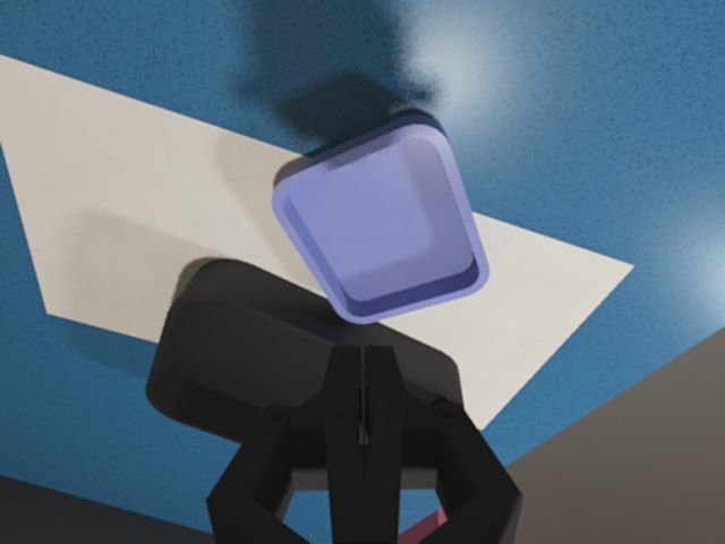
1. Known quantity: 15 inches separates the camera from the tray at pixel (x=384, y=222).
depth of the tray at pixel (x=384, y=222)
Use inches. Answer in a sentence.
The scene depth at the tray at pixel (x=384, y=222) is 15 inches.
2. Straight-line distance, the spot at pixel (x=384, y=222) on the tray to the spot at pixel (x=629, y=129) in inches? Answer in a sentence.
The distance from the spot at pixel (x=384, y=222) on the tray to the spot at pixel (x=629, y=129) is 9 inches.
